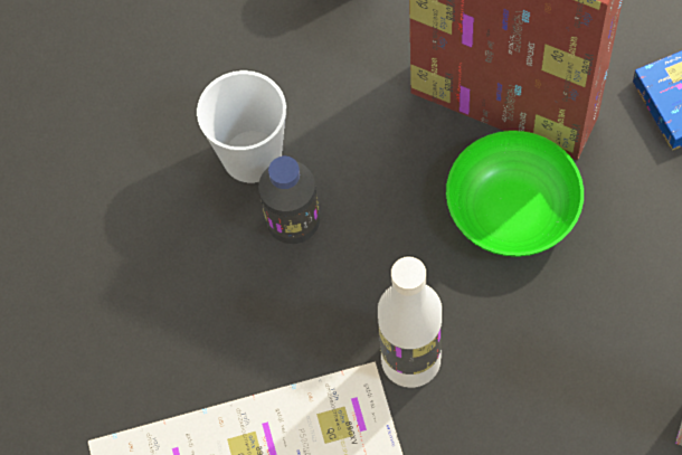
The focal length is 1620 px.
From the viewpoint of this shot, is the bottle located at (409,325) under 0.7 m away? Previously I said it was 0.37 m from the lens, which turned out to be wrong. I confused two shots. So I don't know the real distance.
No.
